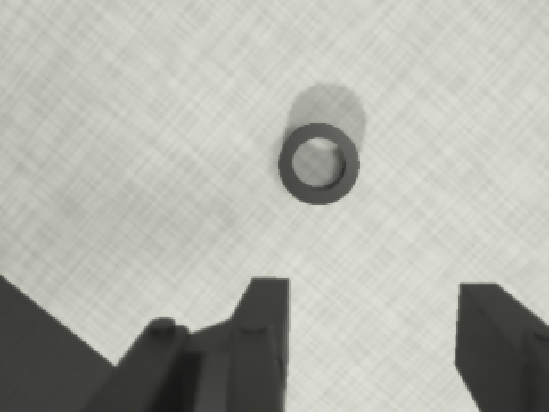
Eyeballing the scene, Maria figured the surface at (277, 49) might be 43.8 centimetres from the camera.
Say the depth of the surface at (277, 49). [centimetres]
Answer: 33.6
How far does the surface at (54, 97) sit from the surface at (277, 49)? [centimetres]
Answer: 14.1
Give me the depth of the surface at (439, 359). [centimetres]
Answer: 37
